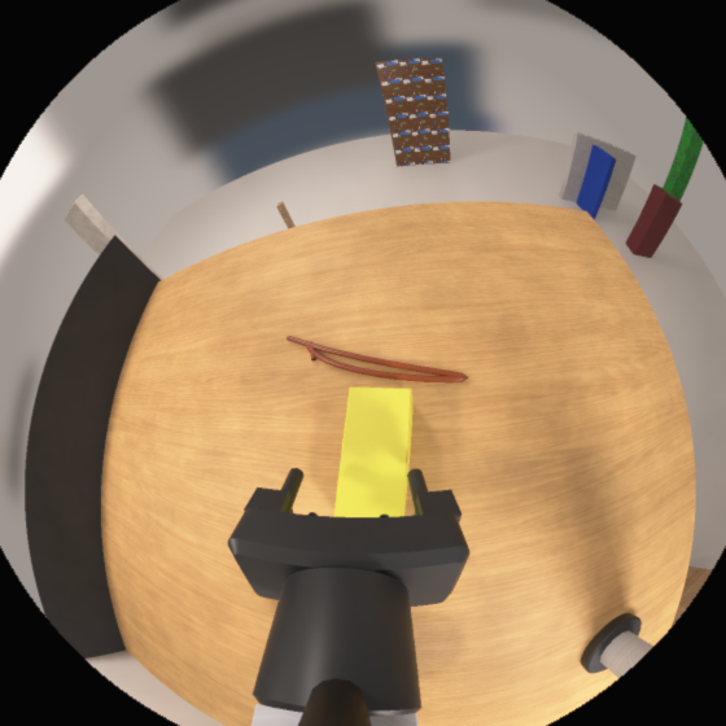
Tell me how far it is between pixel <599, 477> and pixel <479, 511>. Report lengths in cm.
14.5
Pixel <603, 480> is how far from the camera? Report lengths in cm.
15.9
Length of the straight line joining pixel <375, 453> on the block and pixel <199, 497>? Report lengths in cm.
25.2
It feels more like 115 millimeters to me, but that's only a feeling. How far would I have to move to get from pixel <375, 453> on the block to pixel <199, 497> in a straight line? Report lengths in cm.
25.2
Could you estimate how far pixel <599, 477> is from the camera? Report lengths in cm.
16.2
